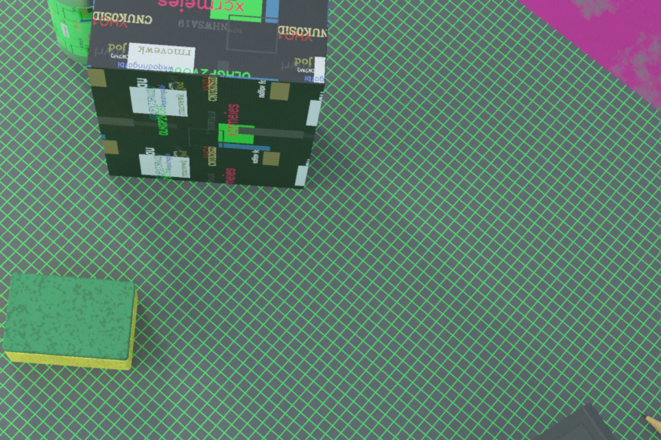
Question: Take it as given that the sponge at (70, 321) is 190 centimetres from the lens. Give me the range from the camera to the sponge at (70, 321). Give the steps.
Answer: Distance from the camera = 190.0 cm (from the question)
There's nothing to calculate: the depth is 190.0 cm.
